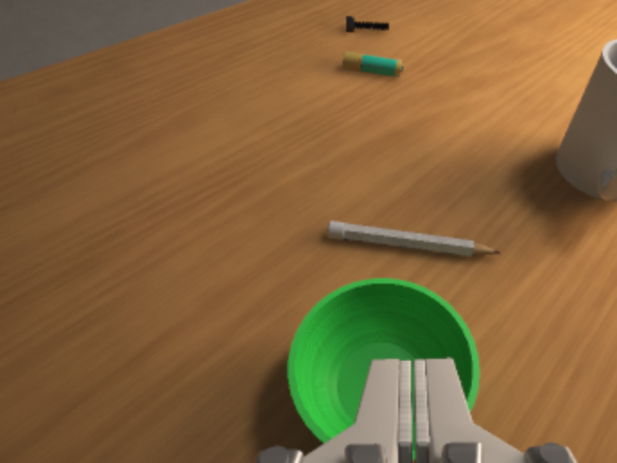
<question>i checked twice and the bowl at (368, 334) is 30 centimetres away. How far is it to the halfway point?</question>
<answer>That comes to 15 centimetres.</answer>
